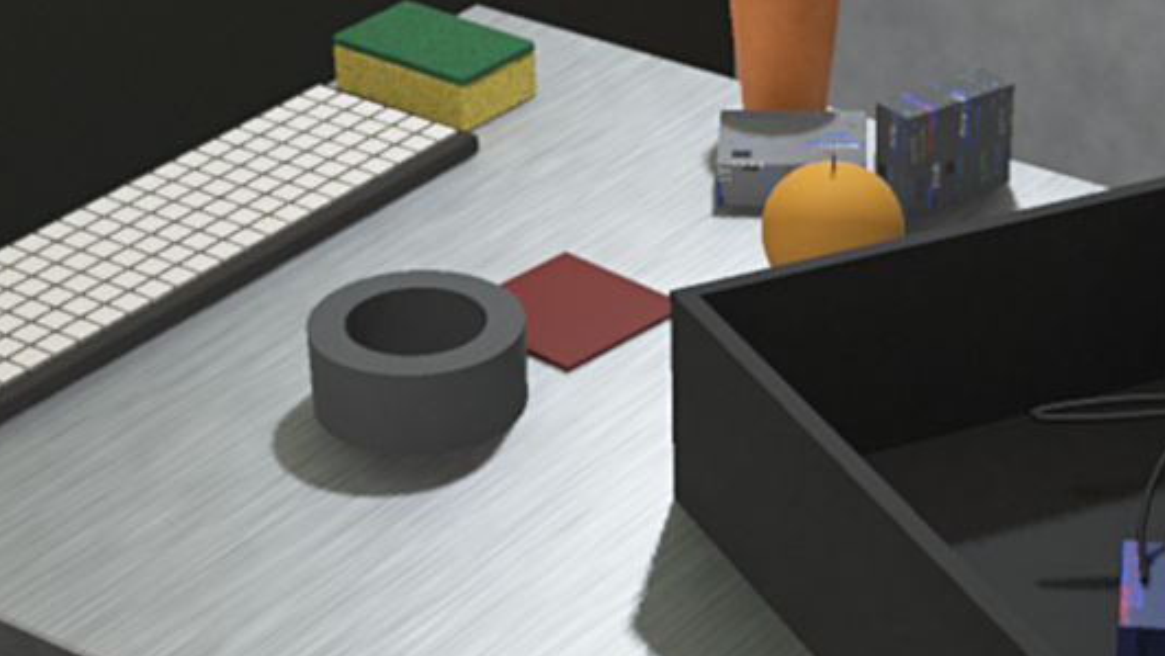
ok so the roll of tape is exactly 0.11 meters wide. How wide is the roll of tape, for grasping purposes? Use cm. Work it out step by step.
True size = 11.0 cm (as stated)
No estimate is needed, so the answer is 11.0 cm.
